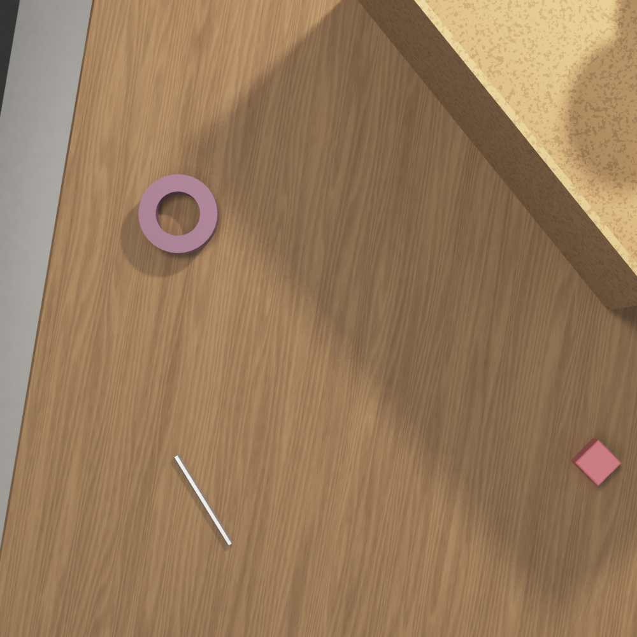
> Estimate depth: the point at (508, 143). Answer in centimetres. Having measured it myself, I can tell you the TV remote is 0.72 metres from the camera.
104
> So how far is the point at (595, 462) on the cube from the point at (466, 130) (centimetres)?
25.6
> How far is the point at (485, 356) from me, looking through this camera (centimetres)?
114.7
